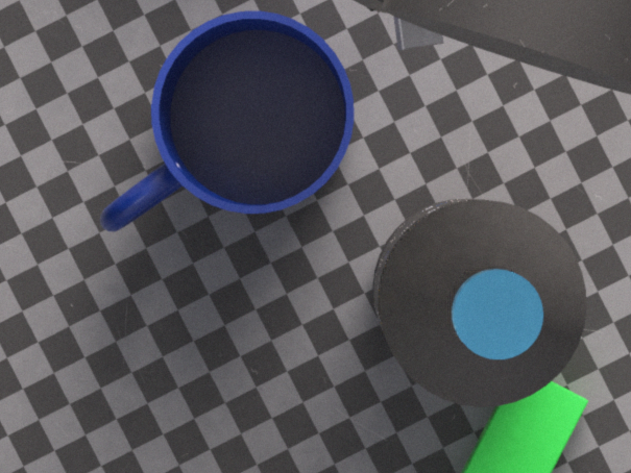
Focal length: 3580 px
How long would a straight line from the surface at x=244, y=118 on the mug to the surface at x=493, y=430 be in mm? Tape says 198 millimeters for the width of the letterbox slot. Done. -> Approx. 166 millimeters
